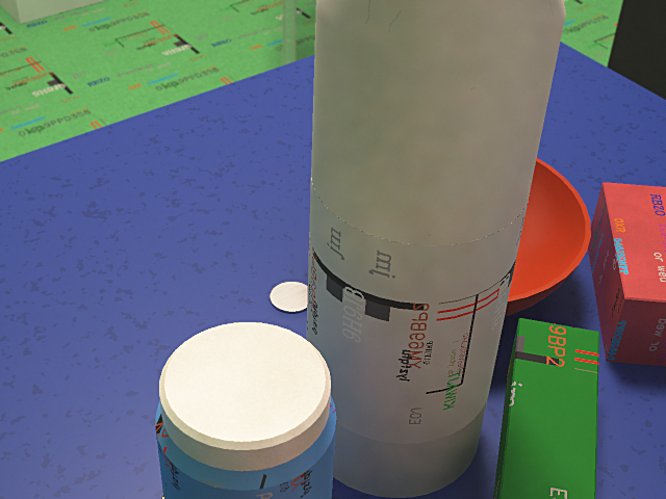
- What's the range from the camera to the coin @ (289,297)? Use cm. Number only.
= 57.5
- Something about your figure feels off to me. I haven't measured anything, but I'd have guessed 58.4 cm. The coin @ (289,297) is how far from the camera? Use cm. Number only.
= 57.5
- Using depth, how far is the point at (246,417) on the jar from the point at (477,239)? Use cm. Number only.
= 11
